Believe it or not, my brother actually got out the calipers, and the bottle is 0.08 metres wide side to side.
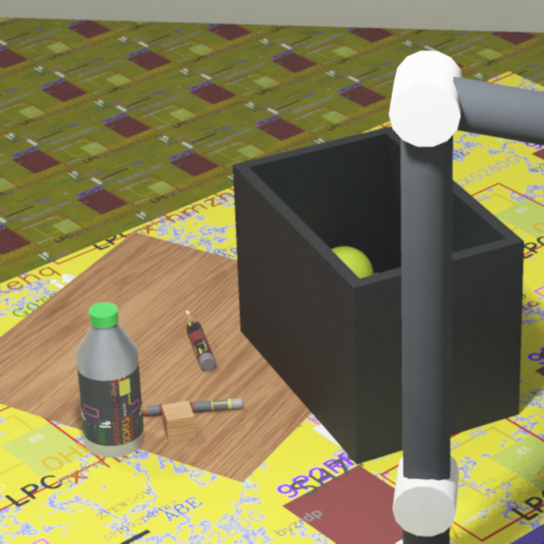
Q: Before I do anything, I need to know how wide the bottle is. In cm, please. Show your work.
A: Real span ≈ 8.0 cm (from the question)
So the width is 8.0 cm.
